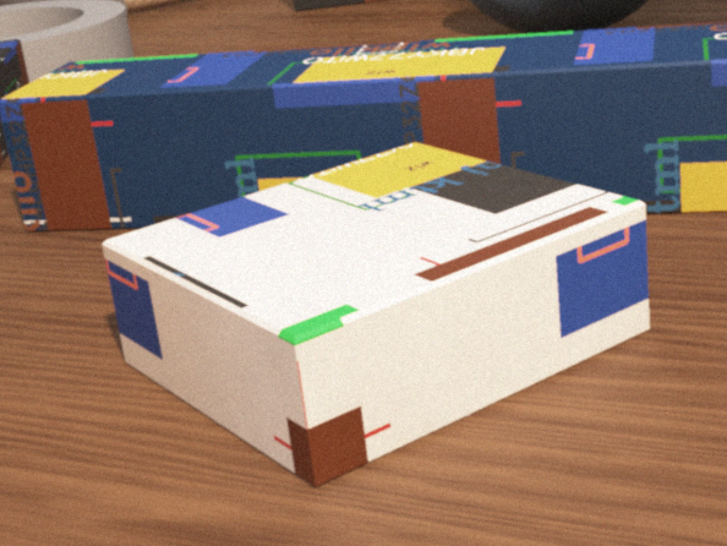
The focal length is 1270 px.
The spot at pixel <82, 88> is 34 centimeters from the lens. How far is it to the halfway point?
Going by the figure you gave, it's 17 centimeters.

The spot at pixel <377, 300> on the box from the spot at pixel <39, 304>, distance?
Straight line: 12.1 centimeters.

